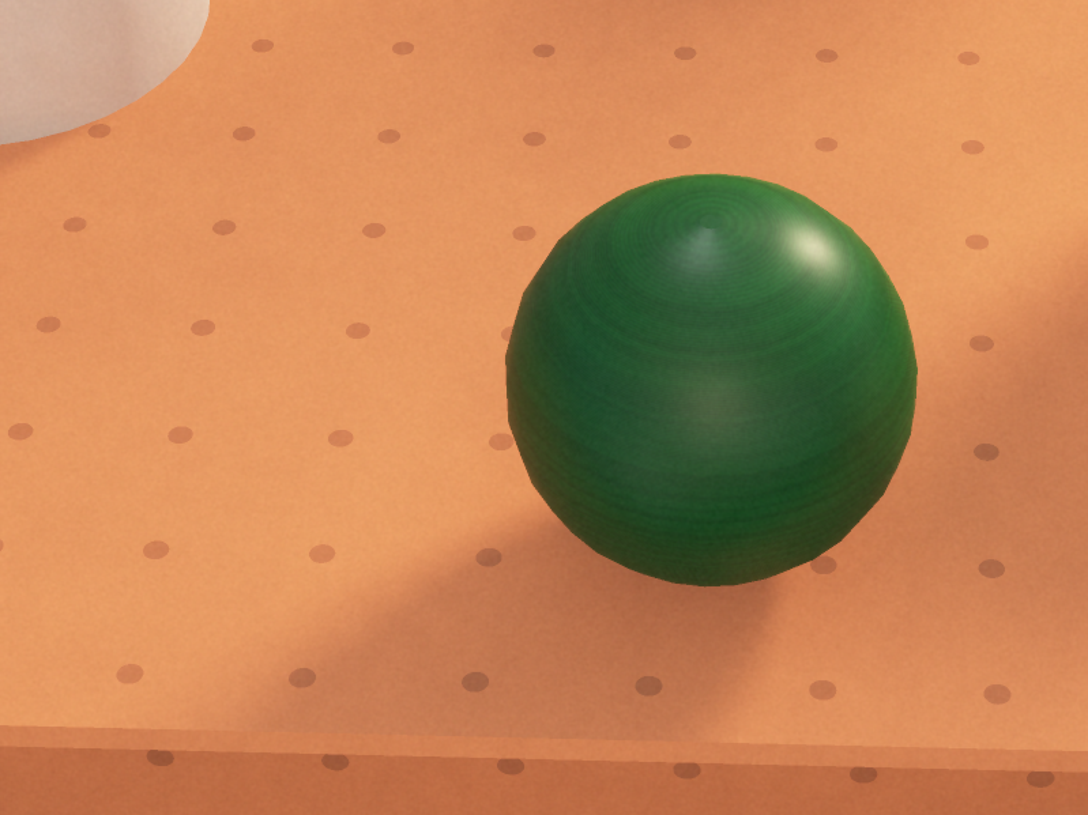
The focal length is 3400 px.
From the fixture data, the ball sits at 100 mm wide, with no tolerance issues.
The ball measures 100 mm across.
